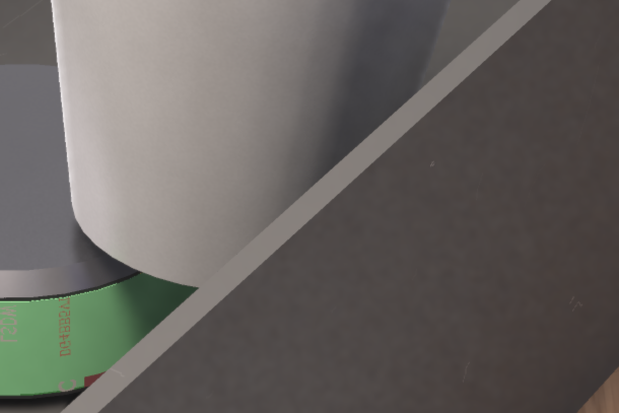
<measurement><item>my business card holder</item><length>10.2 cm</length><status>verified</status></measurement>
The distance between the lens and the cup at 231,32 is 61.9 cm.
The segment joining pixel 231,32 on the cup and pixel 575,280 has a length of 10 cm.
